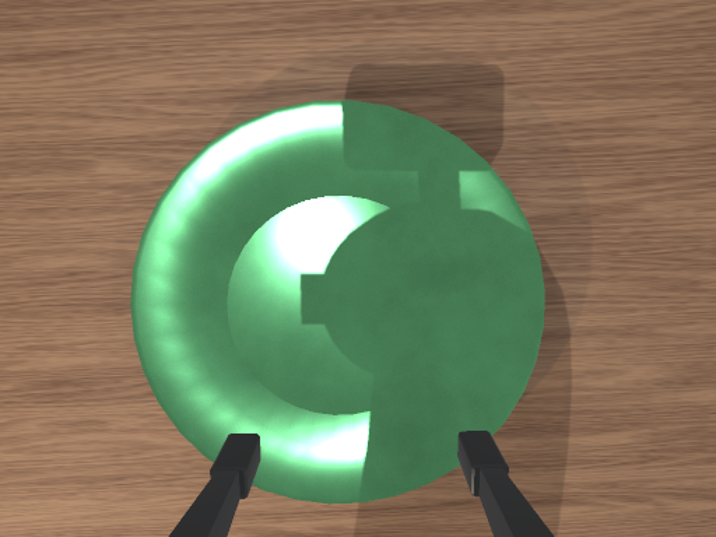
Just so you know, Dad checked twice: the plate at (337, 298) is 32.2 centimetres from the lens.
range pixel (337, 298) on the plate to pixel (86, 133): 20.1 centimetres
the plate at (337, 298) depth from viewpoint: 32.2 centimetres
